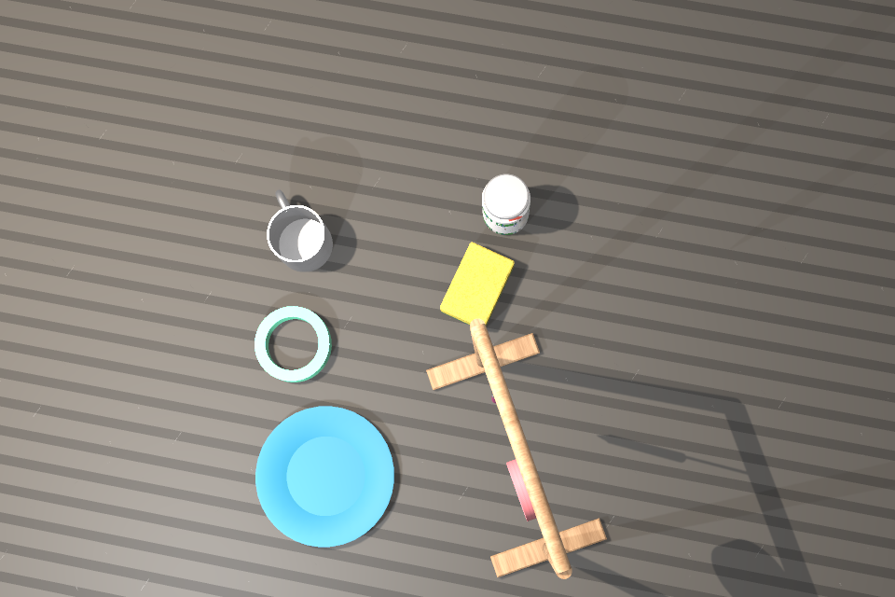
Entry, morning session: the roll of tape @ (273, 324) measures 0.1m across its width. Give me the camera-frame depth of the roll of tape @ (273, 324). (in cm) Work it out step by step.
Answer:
Real span = 10.0 cm (given)
Edges: (266, 371), (319, 318)
Apparent span = √((319 − 266)² + (371 − 318)²) = 75 px
Focal length ≈ 1210 px
Distance = focal length × real span / apparent span = 1210 × 10.0 / 75 = 161.3 cm
